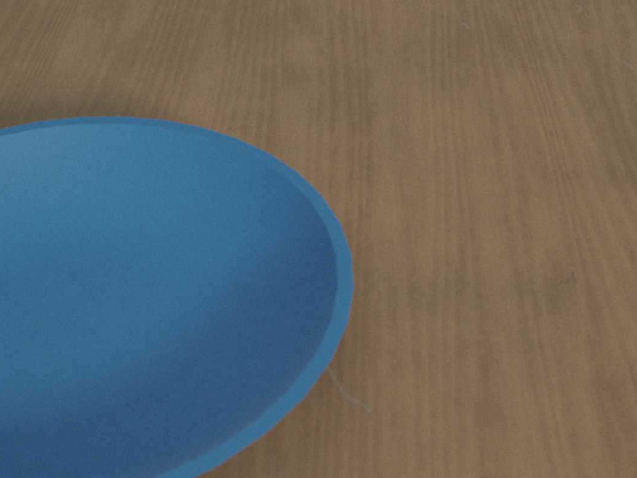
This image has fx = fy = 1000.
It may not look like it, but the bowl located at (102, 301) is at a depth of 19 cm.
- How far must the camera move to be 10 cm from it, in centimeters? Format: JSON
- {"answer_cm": 9}
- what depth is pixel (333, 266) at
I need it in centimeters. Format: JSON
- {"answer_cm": 17.6}
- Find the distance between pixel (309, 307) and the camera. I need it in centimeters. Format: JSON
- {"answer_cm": 17.6}
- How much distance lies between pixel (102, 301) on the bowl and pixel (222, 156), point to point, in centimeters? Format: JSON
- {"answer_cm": 3.8}
